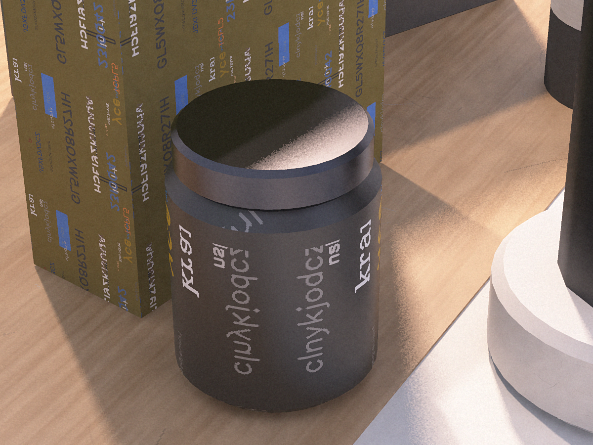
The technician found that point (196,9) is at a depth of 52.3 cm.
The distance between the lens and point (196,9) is 52.3 cm.
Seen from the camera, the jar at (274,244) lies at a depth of 46.8 cm.
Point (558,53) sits 69.5 cm from the camera.
